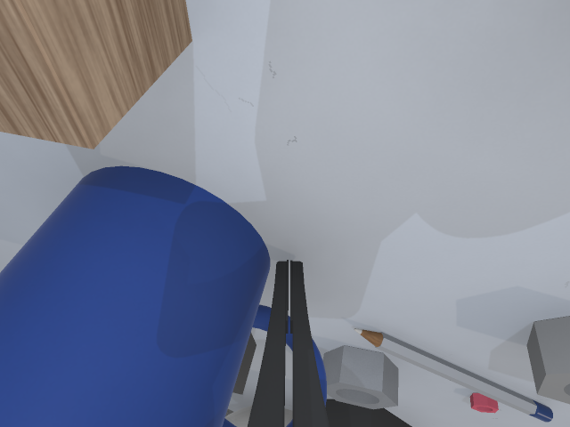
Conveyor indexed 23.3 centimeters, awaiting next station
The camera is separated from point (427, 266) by 12.8 centimeters.
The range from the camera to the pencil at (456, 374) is 18 centimeters.
